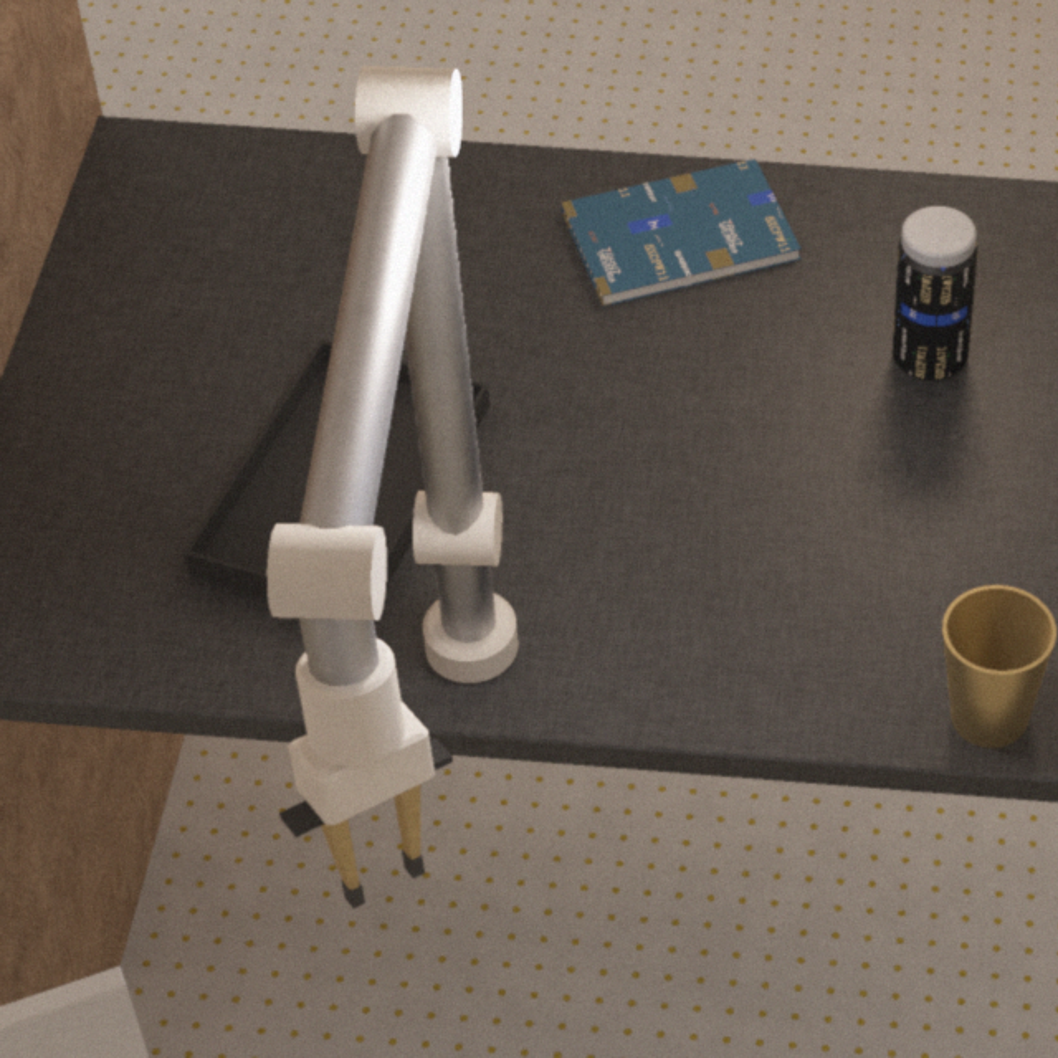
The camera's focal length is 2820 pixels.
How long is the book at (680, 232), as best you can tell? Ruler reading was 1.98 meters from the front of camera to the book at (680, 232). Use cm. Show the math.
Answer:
Distance = 198.0 cm (from the question)
Edge pixels: (581, 254), (778, 207)
Apparent size = √((778 − 581)² + (254 − 207)²) = 203 px
Actual size = distance × apparent size ÷ focal length = 198.0 × 203 ÷ 2820 = 14.3 cm
